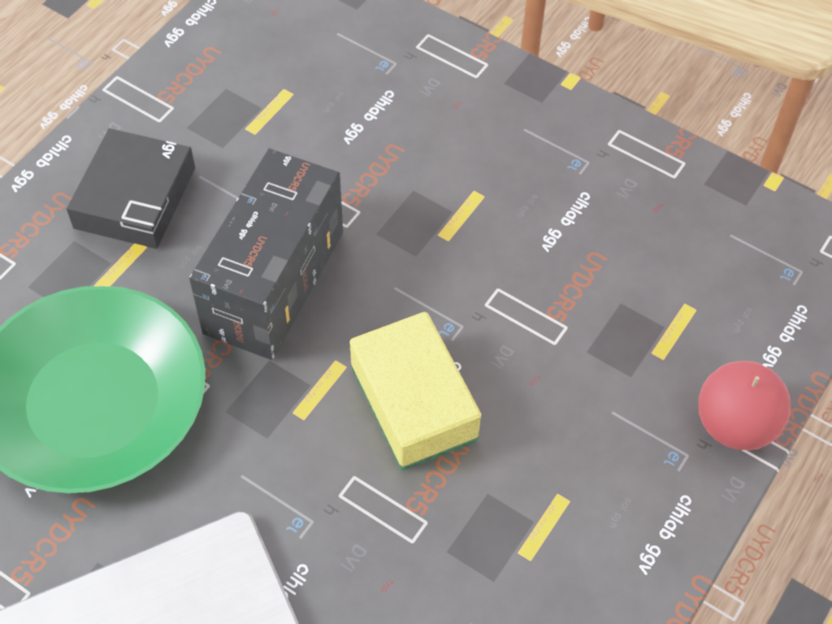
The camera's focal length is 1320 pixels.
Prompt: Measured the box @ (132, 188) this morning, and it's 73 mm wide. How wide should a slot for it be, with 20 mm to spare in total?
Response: That would be 93 mm.

